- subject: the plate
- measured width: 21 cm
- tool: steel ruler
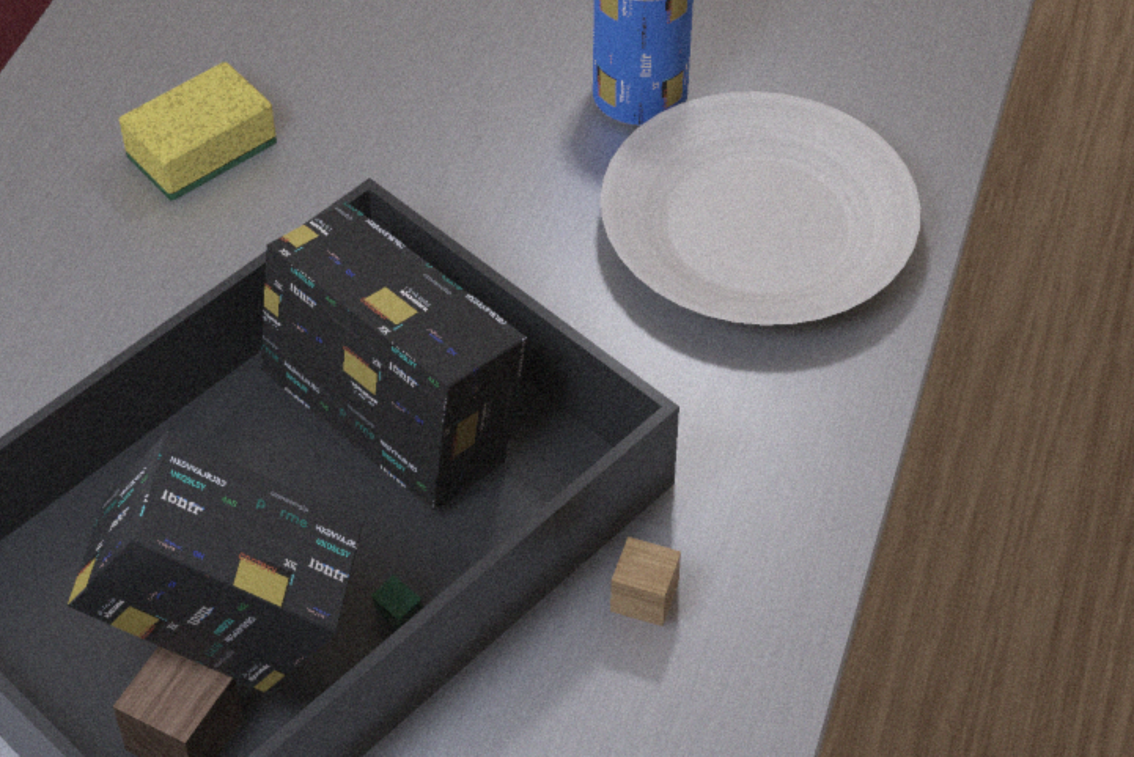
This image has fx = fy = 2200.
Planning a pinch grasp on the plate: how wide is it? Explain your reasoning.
Physical size = 21.0 cm, as given
So the width is 21.0 cm.
